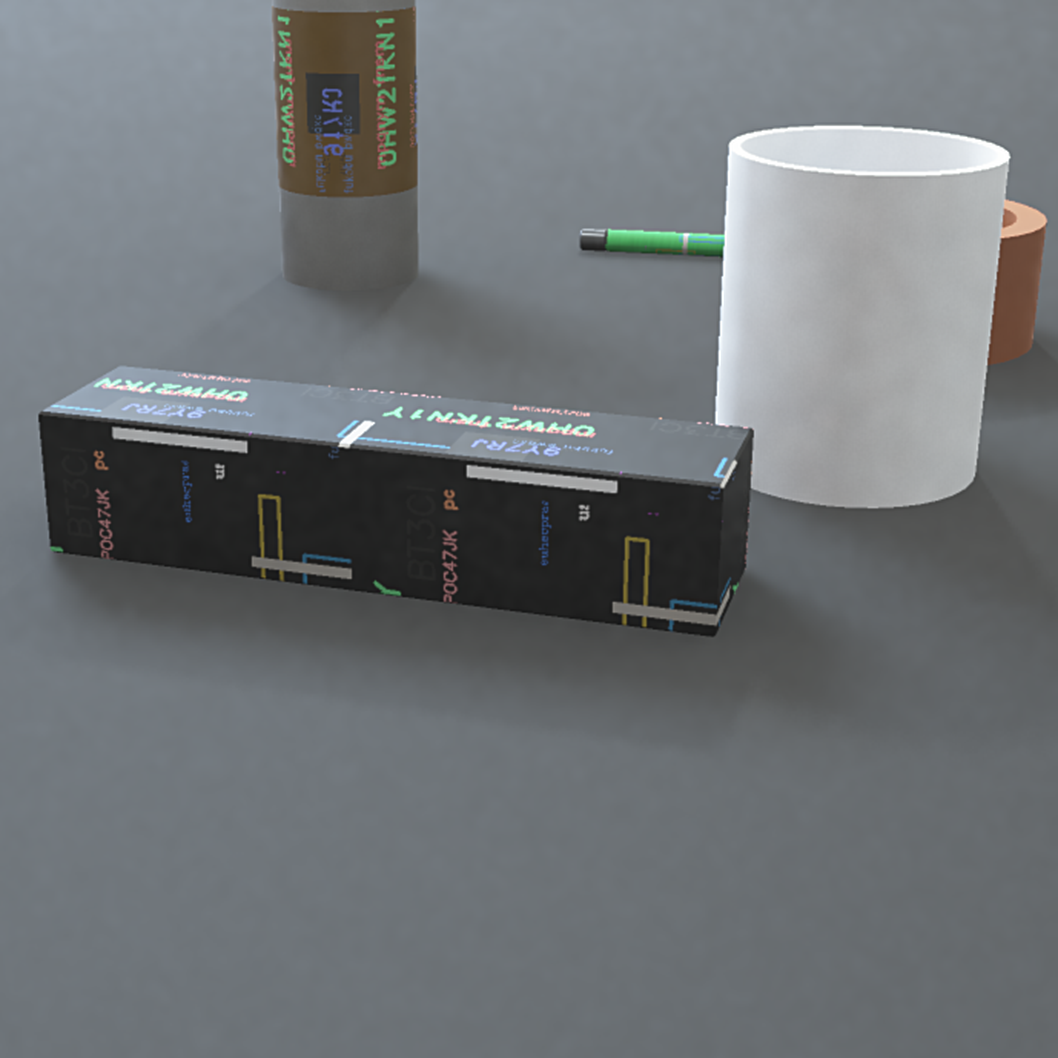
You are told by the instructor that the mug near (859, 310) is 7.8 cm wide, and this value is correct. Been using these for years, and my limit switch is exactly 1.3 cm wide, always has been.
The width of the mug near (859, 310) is 7.8 cm.
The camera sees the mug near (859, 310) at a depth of 50.7 cm.
